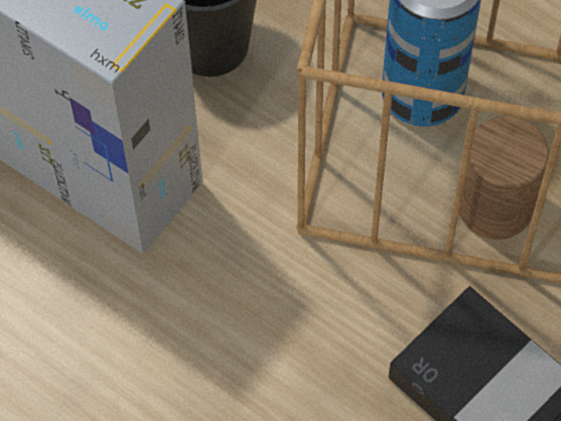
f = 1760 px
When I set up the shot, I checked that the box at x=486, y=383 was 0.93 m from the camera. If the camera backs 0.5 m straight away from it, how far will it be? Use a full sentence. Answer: That comes to 1.43 m.
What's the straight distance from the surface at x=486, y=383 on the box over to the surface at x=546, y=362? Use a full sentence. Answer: The 3D distance between the surface at x=486, y=383 on the box and the surface at x=546, y=362 comes to 0.034 m.
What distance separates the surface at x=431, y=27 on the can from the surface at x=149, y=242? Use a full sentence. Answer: Taking depth into account, the surface at x=431, y=27 on the can and the surface at x=149, y=242 are 0.2 m apart.
